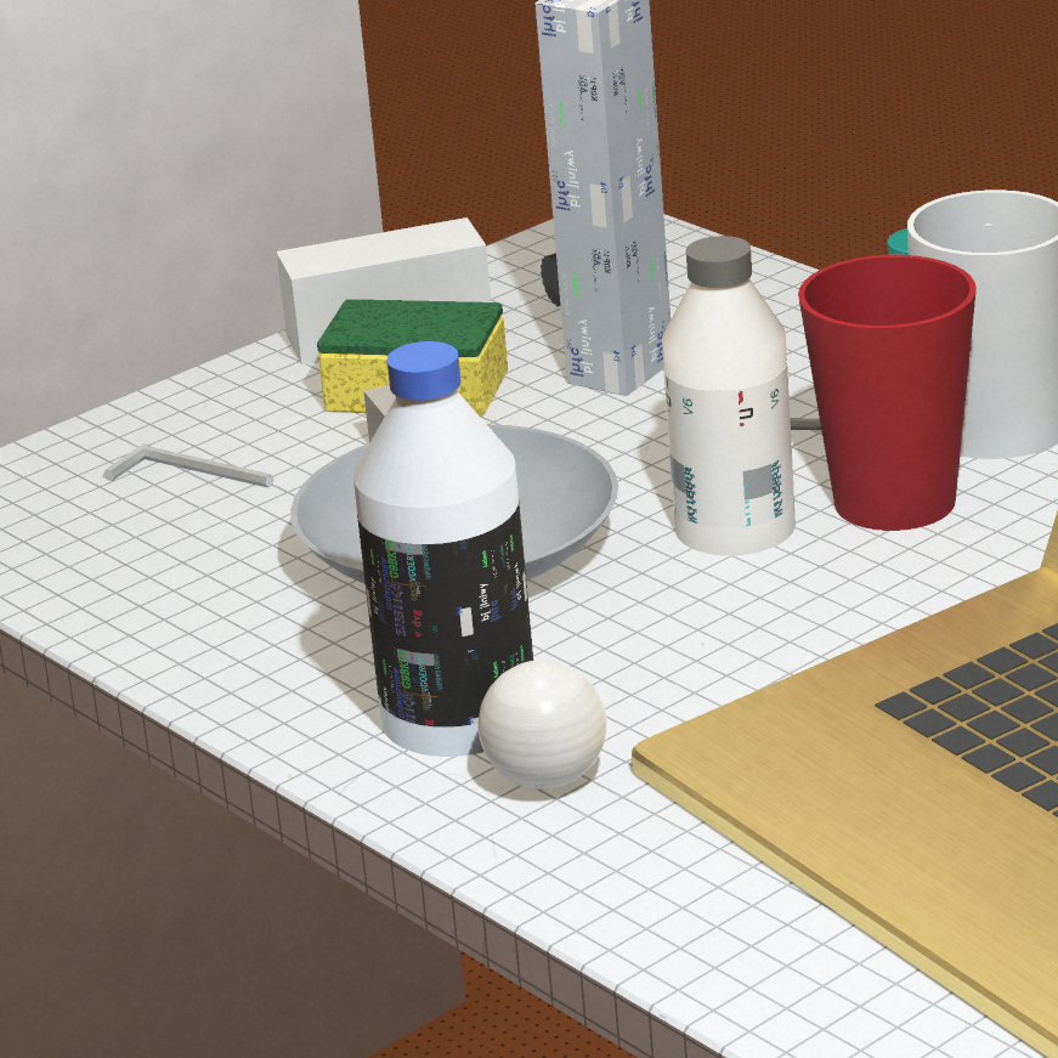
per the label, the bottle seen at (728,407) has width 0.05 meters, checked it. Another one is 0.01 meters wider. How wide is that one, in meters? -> 0.06 meters.
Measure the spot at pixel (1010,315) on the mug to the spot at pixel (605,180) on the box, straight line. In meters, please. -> 0.19 meters.
